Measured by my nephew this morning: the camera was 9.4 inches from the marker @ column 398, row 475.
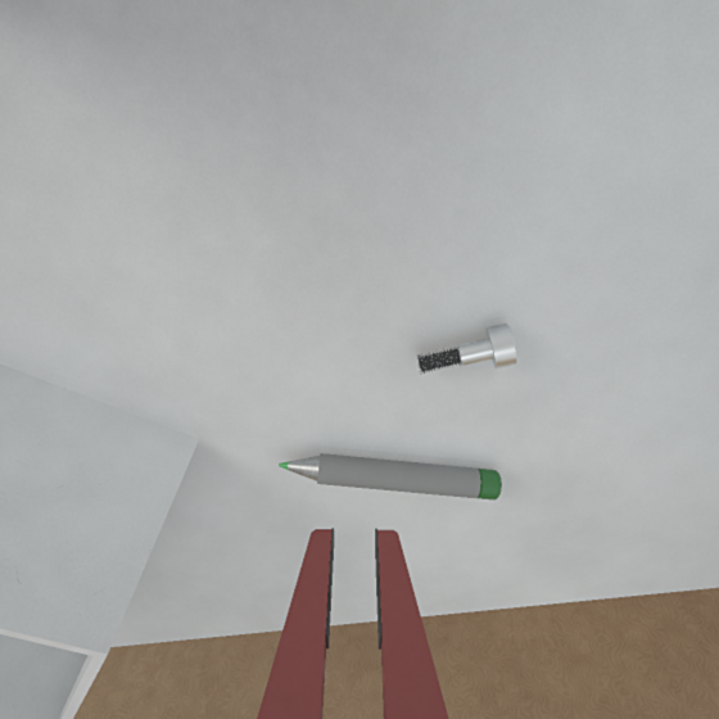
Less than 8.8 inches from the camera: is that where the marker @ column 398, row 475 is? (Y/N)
N
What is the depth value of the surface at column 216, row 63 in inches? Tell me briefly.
The camera is 5.9 inches from the surface at column 216, row 63.
